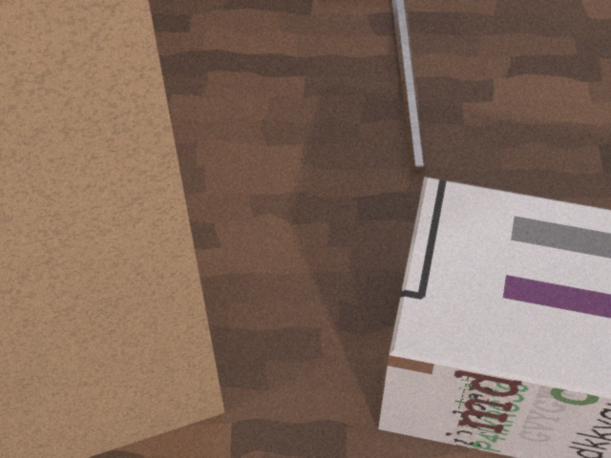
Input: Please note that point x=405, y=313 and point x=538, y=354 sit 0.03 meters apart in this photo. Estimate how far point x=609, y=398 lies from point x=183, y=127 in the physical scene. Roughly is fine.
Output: 0.15 meters
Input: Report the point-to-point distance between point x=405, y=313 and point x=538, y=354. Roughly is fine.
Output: 0.03 meters
